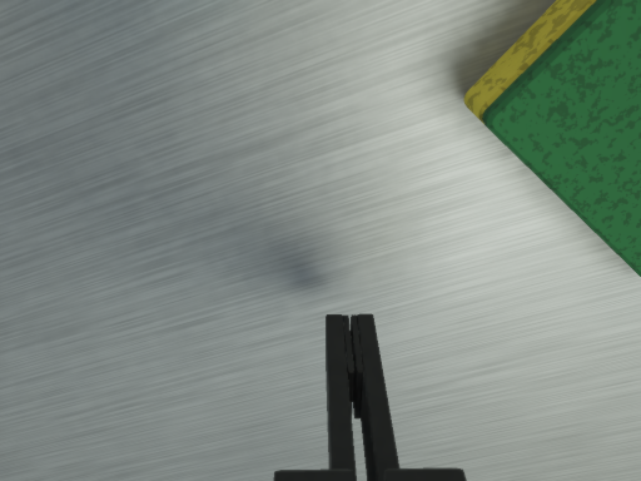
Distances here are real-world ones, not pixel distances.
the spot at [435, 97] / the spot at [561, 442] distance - 6 in.
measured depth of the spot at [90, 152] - 6 in.
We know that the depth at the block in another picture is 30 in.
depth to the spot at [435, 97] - 5 in.
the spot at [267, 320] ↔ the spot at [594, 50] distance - 5 in.
